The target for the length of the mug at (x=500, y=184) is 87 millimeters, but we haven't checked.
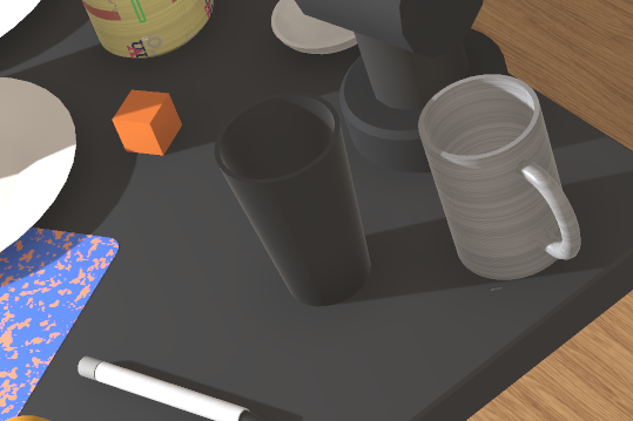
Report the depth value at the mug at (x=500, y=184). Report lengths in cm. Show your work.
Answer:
Real size ~ 11.5 cm
Opposite edges: (466, 79), (529, 274)
Apparent size = sqrt((529 - 466)**2 + (274 - 79)**2) = 205 px
Focal length ~ 2010 px
Depth = focal length * real size / apparent size = 2010 * 11.5 / 205 = 112.8 cm
